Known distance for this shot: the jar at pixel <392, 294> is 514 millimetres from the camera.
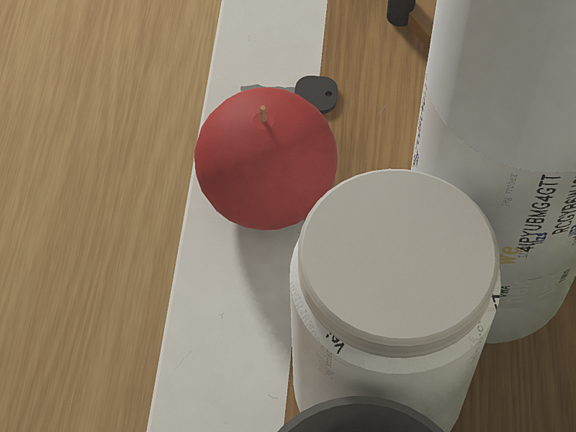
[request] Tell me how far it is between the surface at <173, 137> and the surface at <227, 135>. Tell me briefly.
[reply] I get 1189 millimetres.
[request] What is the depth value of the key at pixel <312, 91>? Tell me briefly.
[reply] That's 807 millimetres.
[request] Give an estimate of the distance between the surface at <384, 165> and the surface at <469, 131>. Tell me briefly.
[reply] 257 millimetres
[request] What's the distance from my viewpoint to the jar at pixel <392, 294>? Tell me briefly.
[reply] You said it's 514 millimetres.
